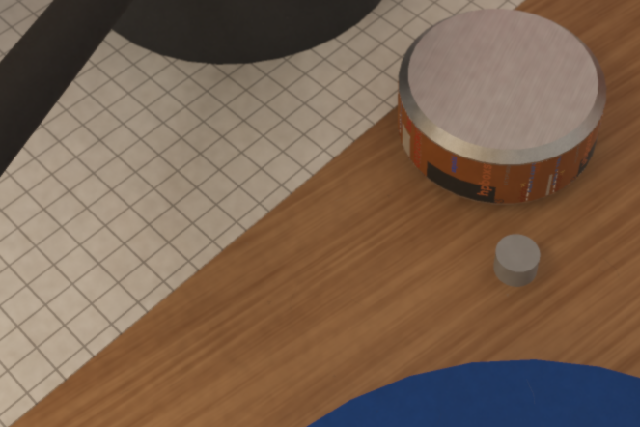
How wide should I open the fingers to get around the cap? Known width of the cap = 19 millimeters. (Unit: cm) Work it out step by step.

Real size ≈ 1.9 cm (as stated)
No estimate is needed, so the answer is 1.9 cm.
